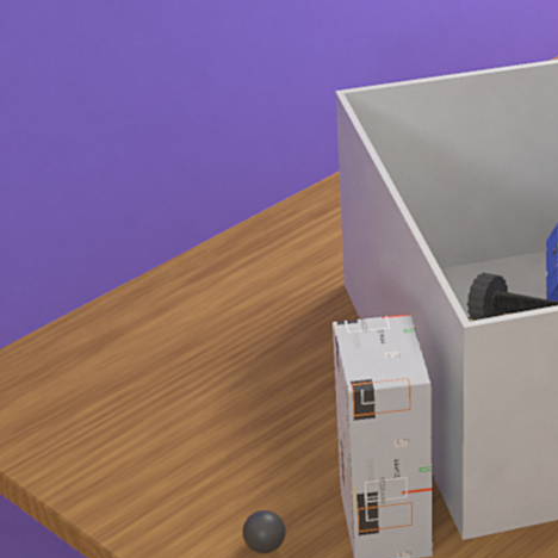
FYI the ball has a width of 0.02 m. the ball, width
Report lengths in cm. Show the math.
Physical size = 2.0 cm, as given
So the width is 2.0 cm.
